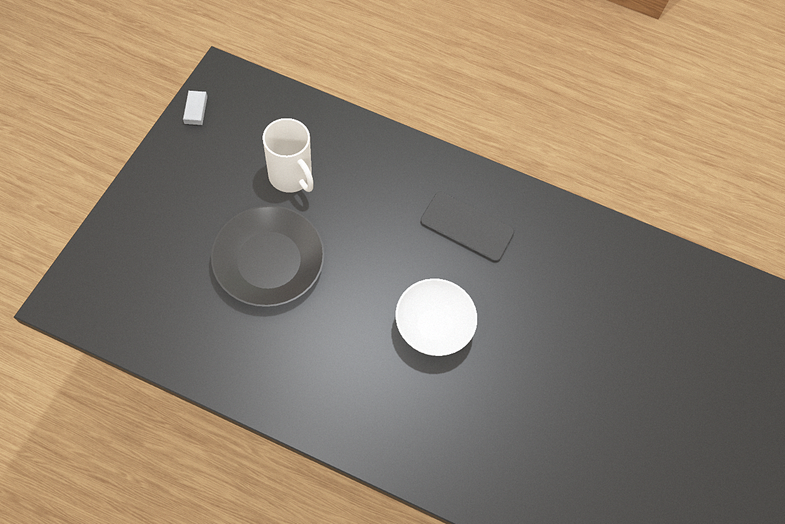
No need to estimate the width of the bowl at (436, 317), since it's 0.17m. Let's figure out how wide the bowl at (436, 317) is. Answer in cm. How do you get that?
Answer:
Real size ≈ 17.0 cm (as stated)
Answer: 17.0 cm
